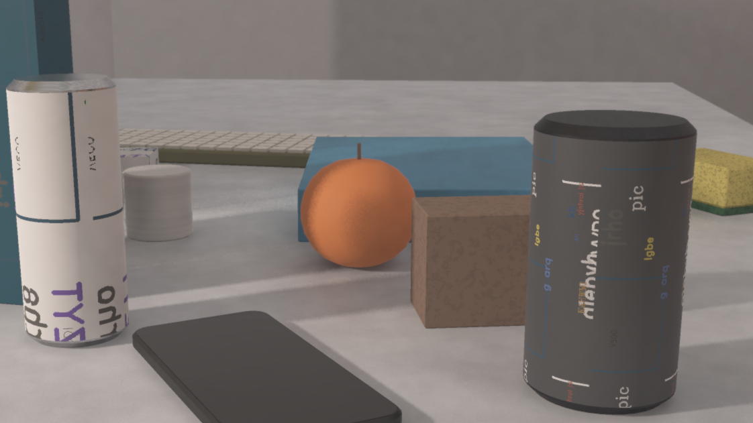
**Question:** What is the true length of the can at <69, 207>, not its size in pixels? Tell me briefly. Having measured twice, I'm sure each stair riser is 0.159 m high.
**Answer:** It's 0.135 m long.

